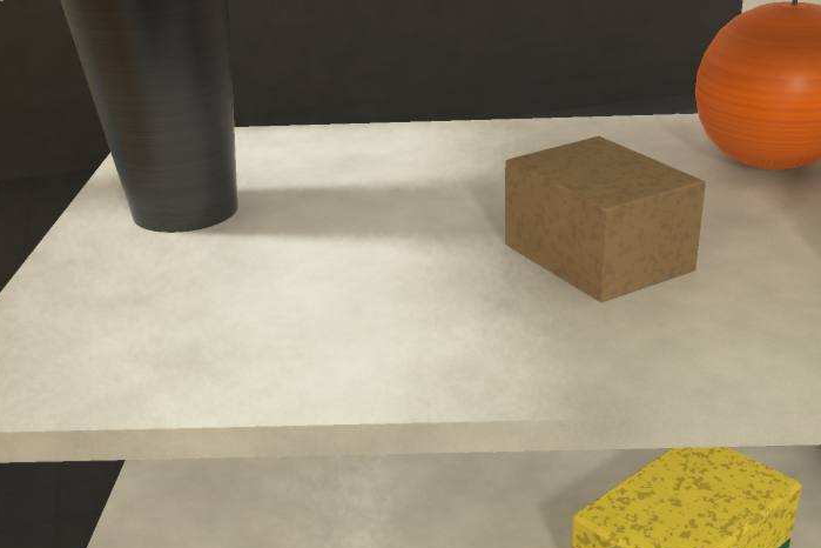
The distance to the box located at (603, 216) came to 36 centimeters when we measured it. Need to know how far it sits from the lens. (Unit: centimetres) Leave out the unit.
36

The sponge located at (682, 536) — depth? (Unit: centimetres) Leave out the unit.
42.1

